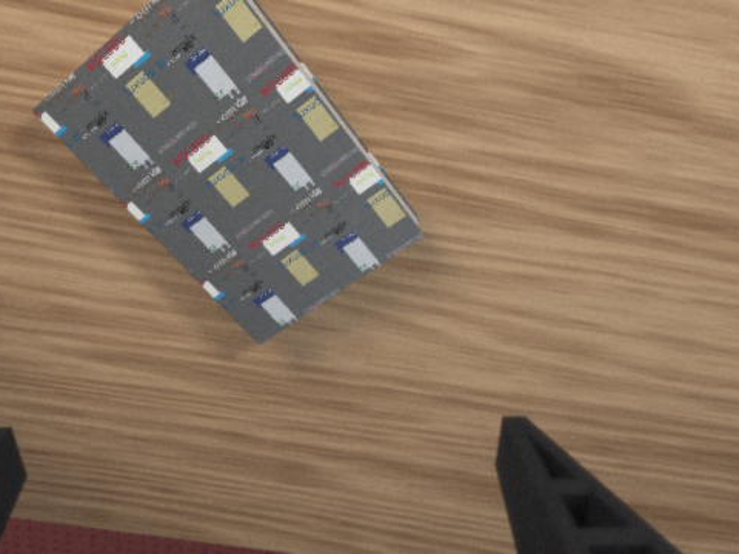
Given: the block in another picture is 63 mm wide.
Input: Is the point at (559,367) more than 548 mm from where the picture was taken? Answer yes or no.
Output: No.
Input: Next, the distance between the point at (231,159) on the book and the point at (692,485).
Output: Looks like 437 mm.
